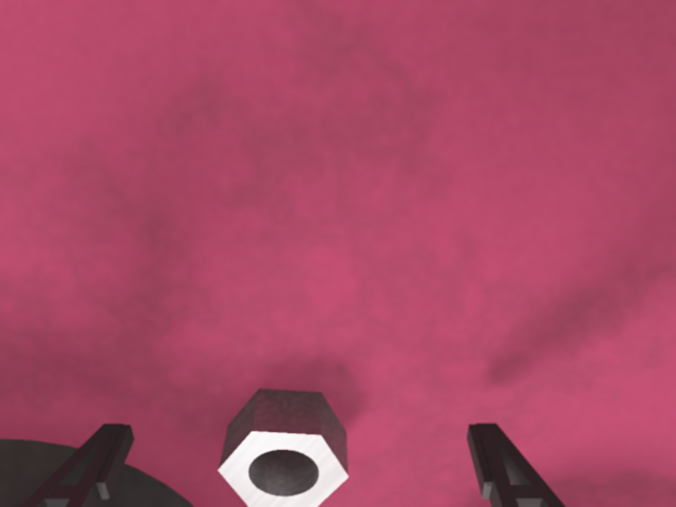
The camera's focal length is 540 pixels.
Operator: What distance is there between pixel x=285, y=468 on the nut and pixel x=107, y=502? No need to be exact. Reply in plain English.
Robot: As the crow flies, pixel x=285, y=468 on the nut to pixel x=107, y=502 is 4cm.
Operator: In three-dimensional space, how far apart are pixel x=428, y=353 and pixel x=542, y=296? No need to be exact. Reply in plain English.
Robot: From pixel x=428, y=353 to pixel x=542, y=296 it is 3cm.
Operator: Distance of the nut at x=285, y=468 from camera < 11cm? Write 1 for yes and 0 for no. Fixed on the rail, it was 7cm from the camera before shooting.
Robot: 1.
